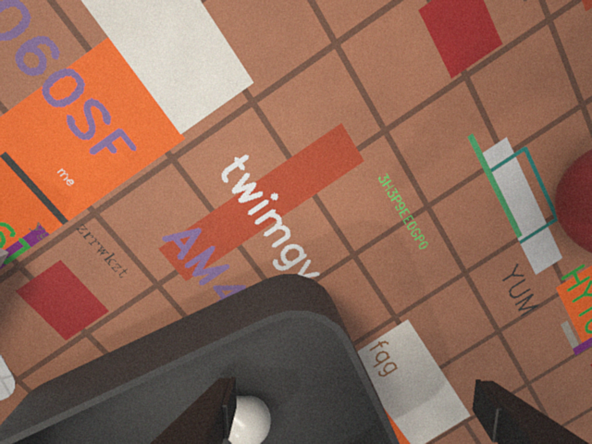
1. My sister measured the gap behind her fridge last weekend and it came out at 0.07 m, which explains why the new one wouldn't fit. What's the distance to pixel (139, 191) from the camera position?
The camera sees pixel (139, 191) at a depth of 0.193 m.
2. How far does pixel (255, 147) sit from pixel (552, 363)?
In the real scene, pixel (552, 363) and pixel (255, 147) are separated by 0.253 m, point to point.
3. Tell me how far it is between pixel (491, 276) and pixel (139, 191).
Measured in 3D, the distance from pixel (491, 276) to pixel (139, 191) is 0.219 m.
